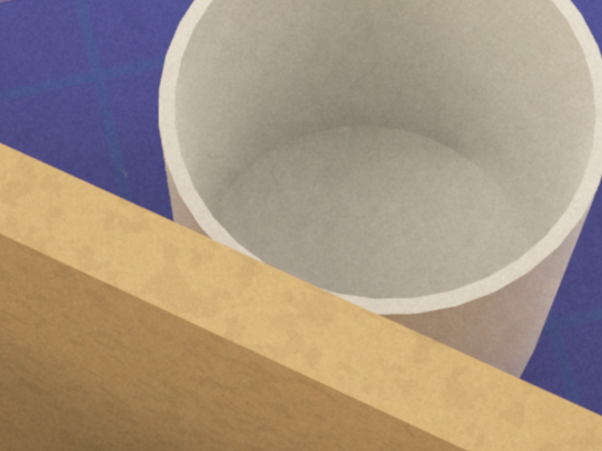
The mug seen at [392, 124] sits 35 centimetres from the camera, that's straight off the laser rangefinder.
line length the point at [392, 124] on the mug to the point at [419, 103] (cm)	1.2
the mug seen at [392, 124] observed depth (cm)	35
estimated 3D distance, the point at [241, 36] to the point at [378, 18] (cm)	2.8
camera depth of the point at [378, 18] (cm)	31.2
